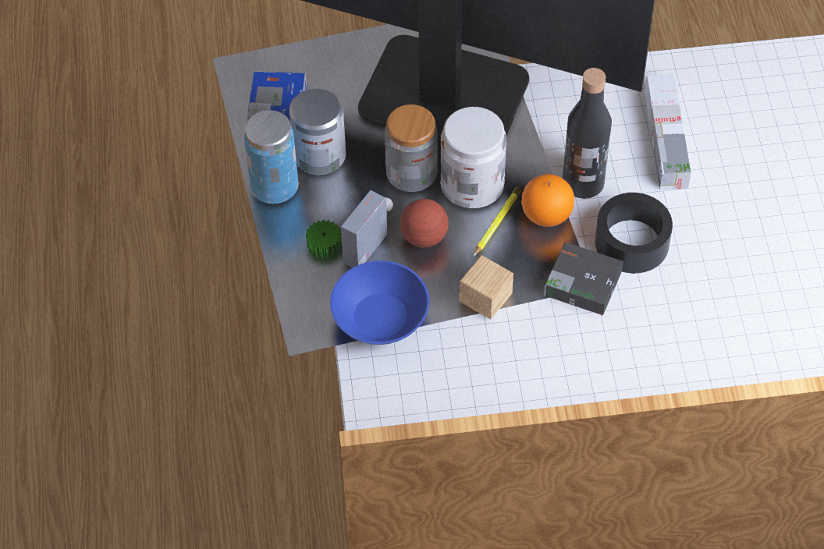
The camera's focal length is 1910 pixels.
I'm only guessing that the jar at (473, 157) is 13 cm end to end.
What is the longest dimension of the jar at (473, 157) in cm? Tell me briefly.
Somewhere around 14 cm.
